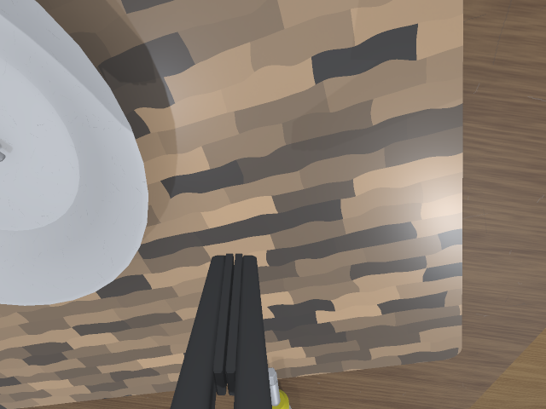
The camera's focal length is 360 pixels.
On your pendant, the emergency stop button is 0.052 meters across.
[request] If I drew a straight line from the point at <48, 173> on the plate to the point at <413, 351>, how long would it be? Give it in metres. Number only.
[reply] 0.25
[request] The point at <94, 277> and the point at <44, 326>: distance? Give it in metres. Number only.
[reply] 0.103
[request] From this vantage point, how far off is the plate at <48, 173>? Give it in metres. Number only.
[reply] 0.17
